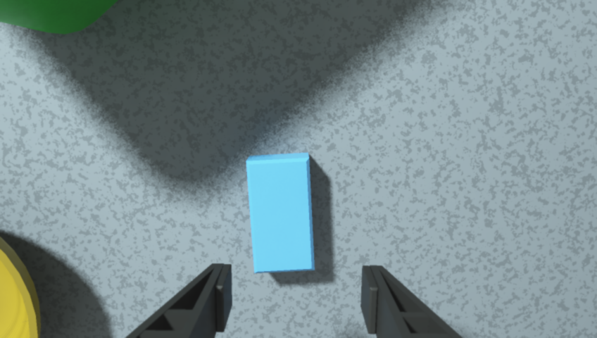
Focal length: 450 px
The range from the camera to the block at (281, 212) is 0.18 meters.
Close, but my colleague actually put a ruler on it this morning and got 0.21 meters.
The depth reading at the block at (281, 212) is 0.21 meters.
